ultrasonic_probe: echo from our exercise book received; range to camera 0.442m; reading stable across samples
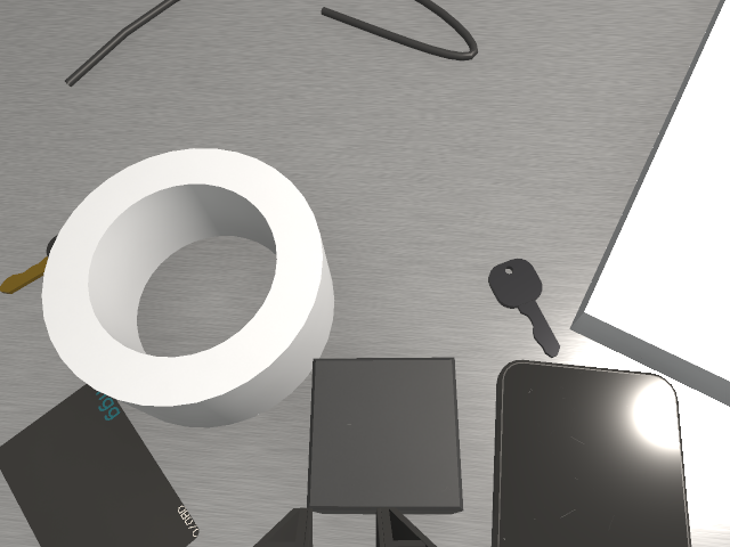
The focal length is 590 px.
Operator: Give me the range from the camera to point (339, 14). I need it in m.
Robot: 0.344m.
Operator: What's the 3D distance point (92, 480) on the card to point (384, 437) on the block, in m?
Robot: About 0.135m apart.
